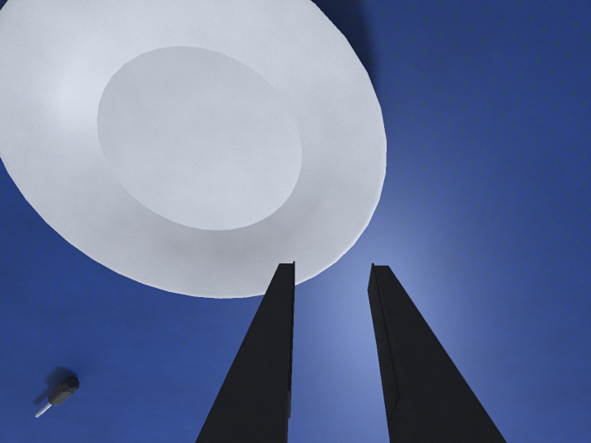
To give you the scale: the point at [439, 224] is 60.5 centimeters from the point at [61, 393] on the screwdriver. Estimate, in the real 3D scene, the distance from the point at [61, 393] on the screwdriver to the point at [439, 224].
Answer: 60.5 centimeters
